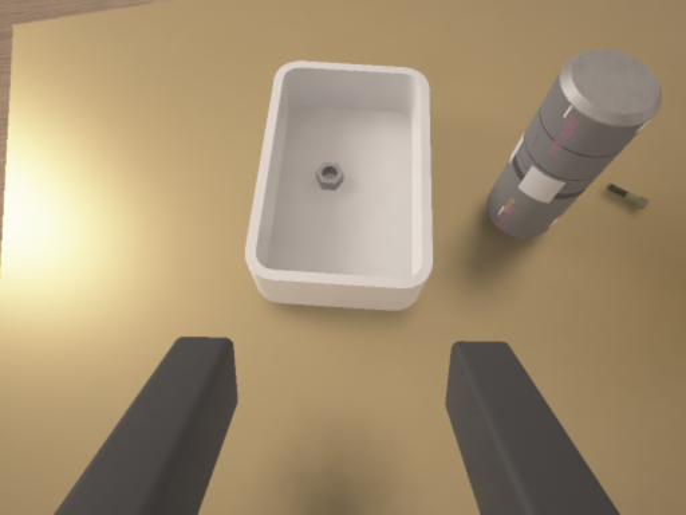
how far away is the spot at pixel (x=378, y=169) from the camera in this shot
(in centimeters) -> about 36.5 centimeters
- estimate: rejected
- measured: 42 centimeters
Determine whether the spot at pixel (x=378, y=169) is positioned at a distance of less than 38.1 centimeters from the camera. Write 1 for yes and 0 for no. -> 0
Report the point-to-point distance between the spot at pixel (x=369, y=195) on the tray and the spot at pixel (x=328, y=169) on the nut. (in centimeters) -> about 4.4 centimeters
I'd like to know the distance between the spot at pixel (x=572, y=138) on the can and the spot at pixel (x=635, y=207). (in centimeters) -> about 18.5 centimeters
